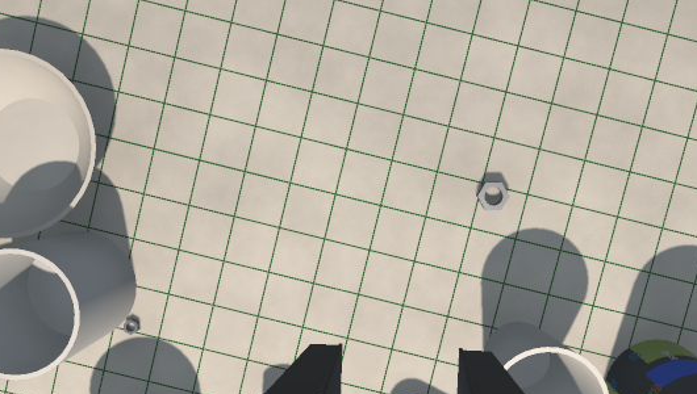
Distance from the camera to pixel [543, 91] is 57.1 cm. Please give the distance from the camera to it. 57.1 cm.
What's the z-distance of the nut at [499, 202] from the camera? 57.2 cm.
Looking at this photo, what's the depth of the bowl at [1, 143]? 61.4 cm.
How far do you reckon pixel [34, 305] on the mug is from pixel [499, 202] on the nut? 46.7 cm.
